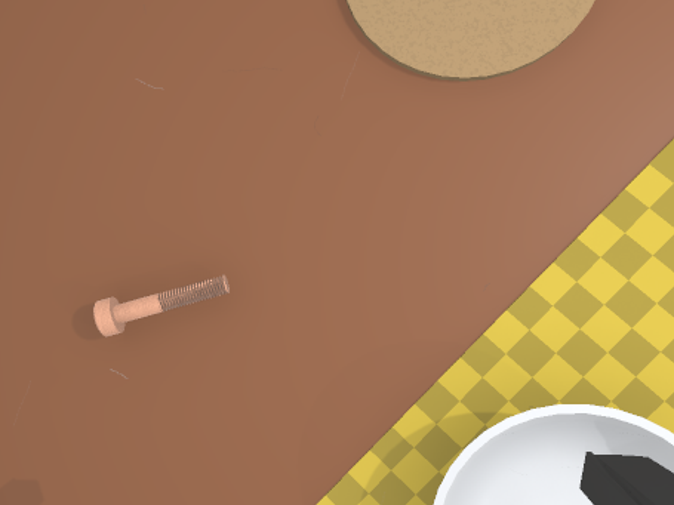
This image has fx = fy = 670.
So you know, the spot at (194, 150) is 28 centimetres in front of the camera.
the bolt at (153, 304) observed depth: 26.2 centimetres
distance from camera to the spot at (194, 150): 28 centimetres
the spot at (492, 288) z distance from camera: 27.2 centimetres
